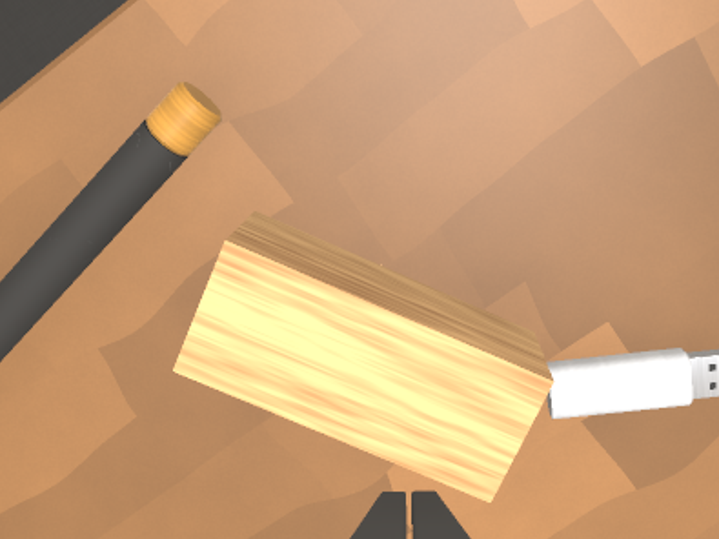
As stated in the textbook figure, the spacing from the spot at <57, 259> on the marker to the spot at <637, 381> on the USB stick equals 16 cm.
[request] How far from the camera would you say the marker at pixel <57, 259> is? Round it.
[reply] 23 cm.
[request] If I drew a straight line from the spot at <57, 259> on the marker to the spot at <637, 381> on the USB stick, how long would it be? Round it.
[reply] 16 cm.
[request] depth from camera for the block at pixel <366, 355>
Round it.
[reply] 20 cm.
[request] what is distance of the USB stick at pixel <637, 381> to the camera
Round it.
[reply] 23 cm.
